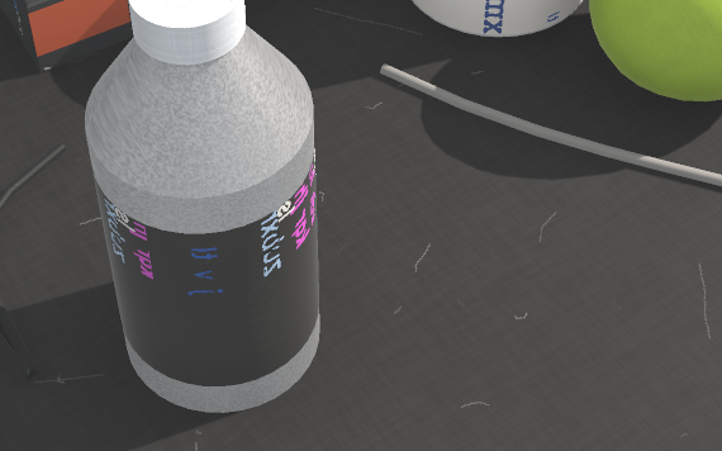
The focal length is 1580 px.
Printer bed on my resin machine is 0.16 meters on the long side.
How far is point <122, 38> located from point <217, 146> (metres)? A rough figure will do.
0.2 meters
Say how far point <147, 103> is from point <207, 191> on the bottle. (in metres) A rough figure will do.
0.03 meters
